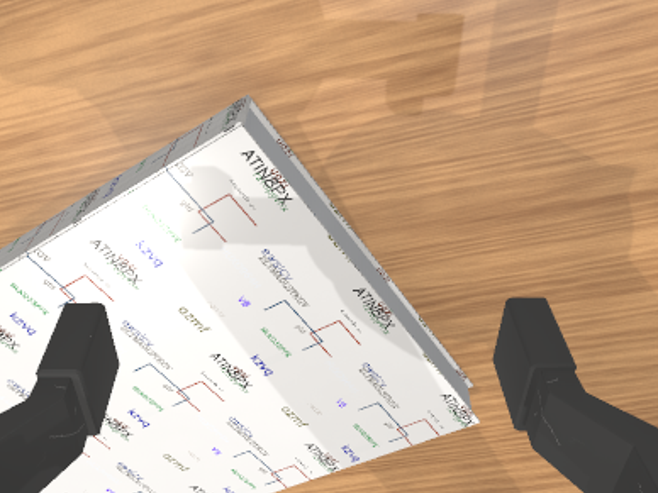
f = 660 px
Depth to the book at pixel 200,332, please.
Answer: 0.248 m
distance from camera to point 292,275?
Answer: 0.229 m
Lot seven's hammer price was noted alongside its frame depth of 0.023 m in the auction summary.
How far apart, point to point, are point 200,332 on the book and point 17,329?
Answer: 0.071 m
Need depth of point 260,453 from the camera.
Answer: 0.293 m
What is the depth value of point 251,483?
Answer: 0.308 m
